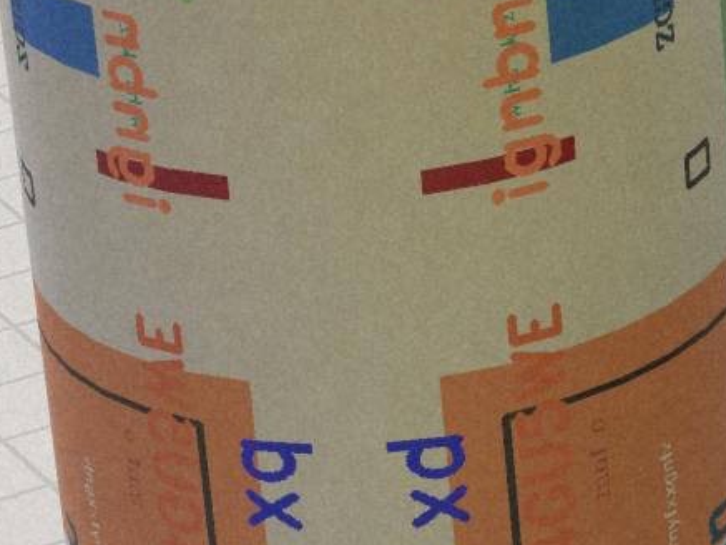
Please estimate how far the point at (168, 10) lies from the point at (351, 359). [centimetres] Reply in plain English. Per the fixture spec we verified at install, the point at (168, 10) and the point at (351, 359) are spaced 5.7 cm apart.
According to the information above, 5.7 cm.
